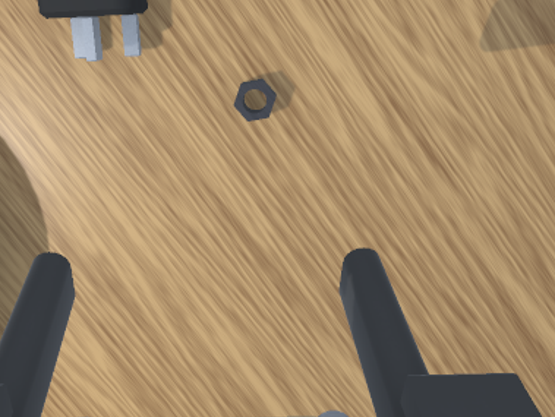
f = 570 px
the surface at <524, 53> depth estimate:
0.236 m
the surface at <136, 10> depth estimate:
0.215 m
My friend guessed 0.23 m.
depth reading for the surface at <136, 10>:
0.215 m
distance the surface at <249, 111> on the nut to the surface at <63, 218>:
0.106 m
